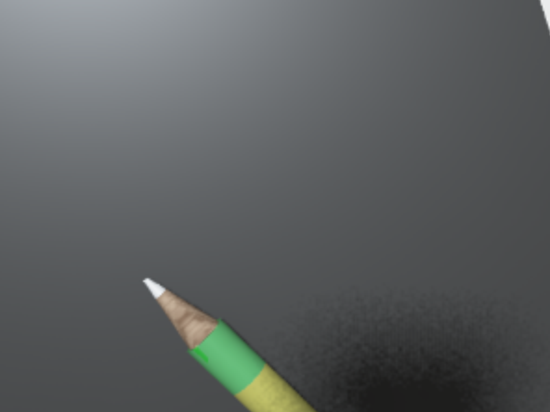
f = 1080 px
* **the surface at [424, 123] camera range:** 253 mm
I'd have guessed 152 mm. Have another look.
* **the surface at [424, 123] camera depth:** 253 mm
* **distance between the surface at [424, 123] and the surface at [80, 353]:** 95 mm
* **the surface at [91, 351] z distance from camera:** 255 mm
